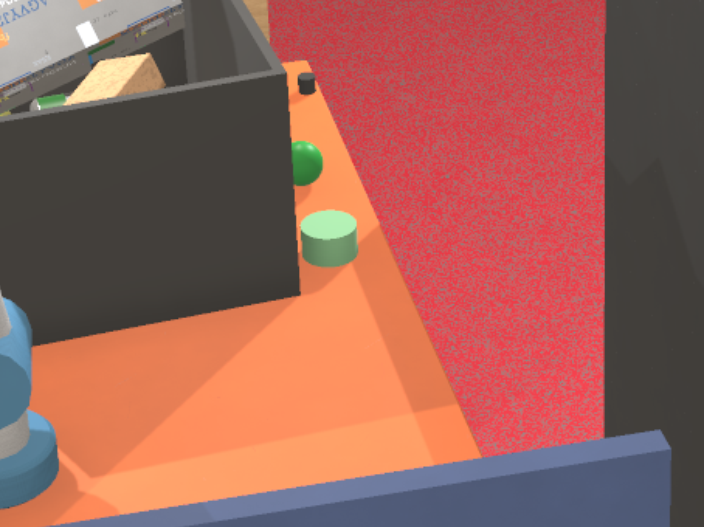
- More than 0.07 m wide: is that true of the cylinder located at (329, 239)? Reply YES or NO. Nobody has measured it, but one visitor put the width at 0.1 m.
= NO
